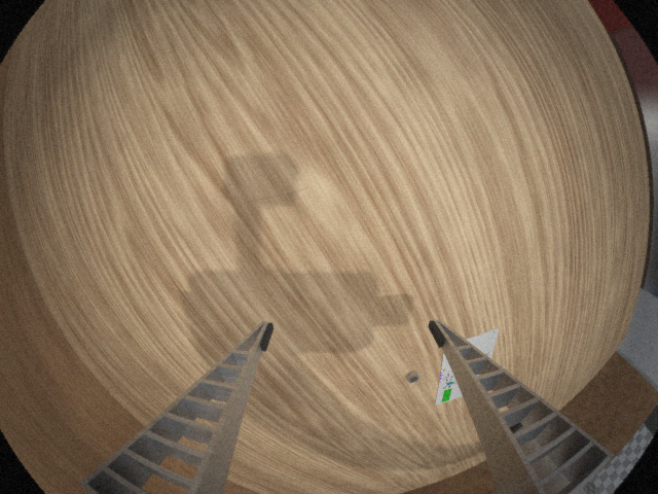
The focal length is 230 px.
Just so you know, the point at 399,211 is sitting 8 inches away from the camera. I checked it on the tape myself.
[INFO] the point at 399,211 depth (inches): 8
